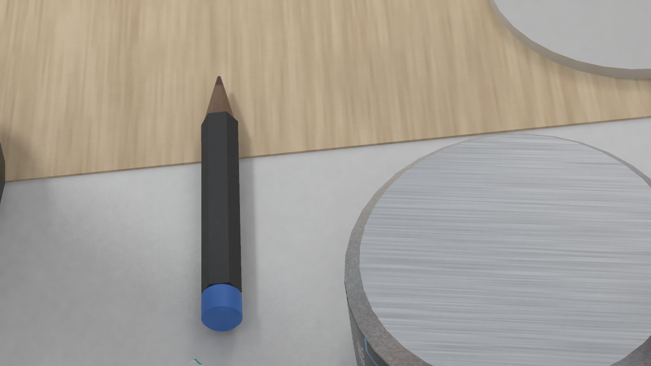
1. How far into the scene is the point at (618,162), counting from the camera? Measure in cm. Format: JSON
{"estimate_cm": 38.7}
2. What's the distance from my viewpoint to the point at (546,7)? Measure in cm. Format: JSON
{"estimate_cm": 47}
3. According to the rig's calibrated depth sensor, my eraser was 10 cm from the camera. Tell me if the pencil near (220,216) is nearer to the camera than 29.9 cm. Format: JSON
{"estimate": false}
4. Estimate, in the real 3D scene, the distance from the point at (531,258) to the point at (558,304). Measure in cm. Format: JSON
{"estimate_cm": 1.5}
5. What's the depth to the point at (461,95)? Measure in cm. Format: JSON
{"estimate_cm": 45.5}
